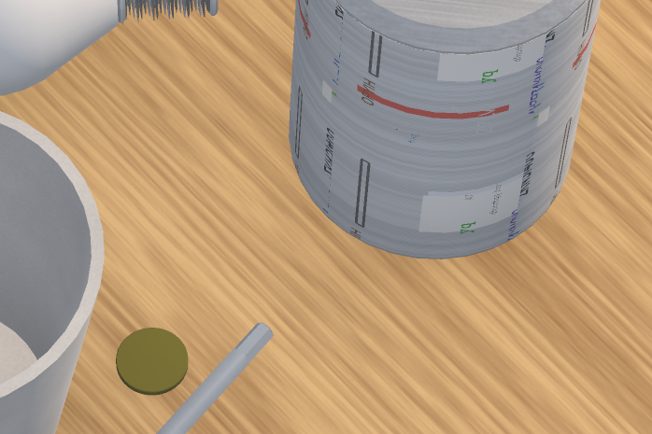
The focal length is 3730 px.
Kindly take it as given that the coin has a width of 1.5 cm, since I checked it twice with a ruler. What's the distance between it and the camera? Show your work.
Actual size = 1.5 cm (your figure)
Edge pixels: (116, 361), (188, 361)
Size in pixels = 188 - 116 = 72 px
Distance = focal length * actual size / size in pixels = 3730 * 1.5 / 72 = 77.7 cm
